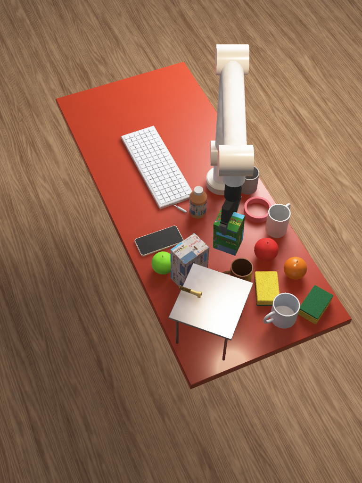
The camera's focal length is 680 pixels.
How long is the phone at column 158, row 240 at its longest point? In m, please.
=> Approximately 0.15 metres.
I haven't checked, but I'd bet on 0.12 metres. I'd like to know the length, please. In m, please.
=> Approximately 0.15 metres.
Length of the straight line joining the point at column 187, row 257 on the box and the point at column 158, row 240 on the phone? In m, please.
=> Approximately 0.25 metres.
